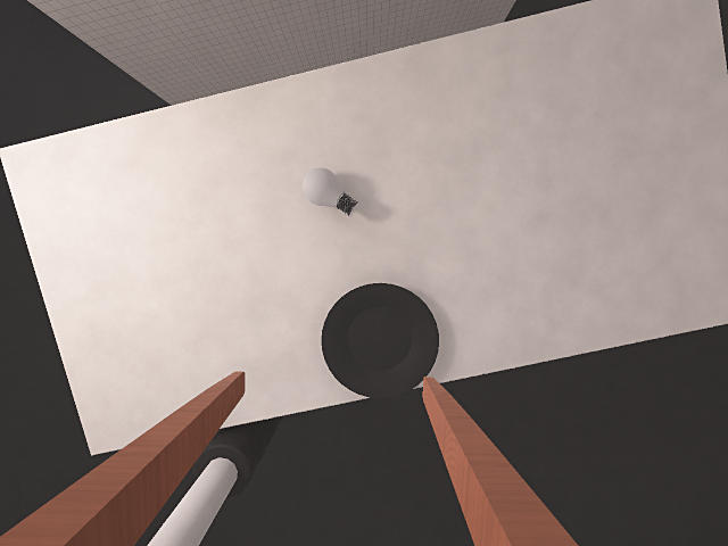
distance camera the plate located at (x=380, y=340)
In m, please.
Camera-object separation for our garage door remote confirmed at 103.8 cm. Measured from the camera, the plate located at (x=380, y=340) is 0.456 meters away.
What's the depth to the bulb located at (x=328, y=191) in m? Along the camera's viewing axis, the bulb located at (x=328, y=191) is 0.399 meters out.
